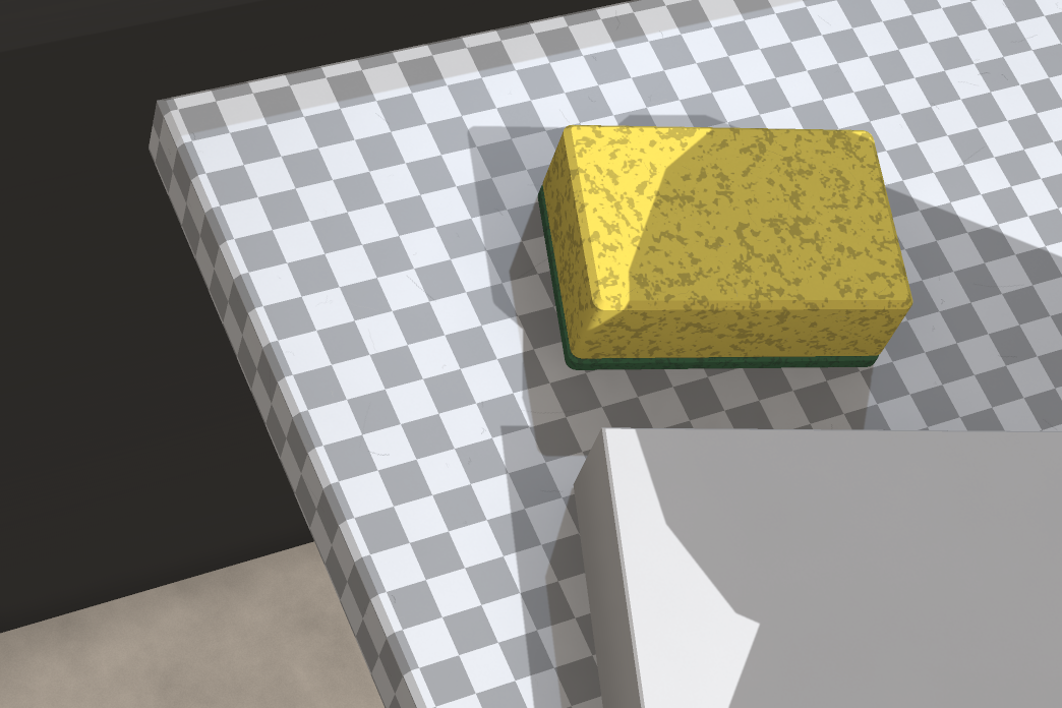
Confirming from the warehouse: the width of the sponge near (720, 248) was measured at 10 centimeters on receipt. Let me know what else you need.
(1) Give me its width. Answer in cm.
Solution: 10
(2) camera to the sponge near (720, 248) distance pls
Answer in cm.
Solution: 106.8
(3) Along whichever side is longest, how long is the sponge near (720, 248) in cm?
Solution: 14.6
